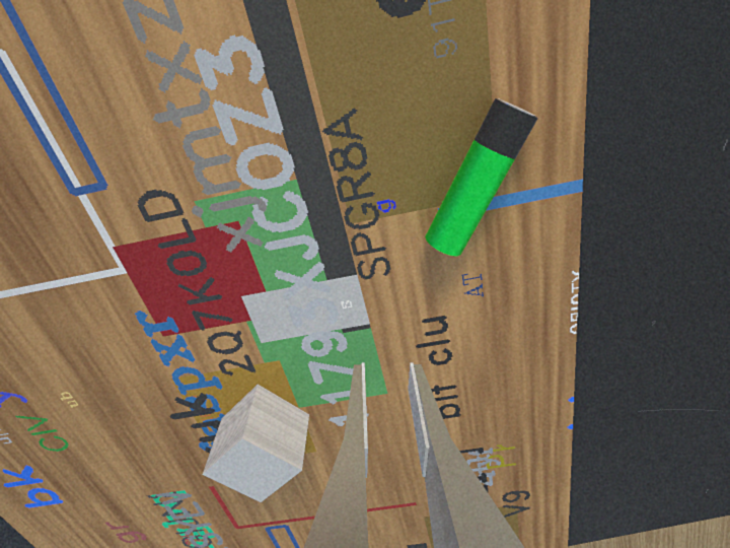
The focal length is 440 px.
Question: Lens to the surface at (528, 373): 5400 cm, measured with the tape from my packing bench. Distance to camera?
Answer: I think there's been a mix-up: it looks like 19.6 cm, not 5400 cm.

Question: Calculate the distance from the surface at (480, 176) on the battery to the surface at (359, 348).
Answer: 9 cm

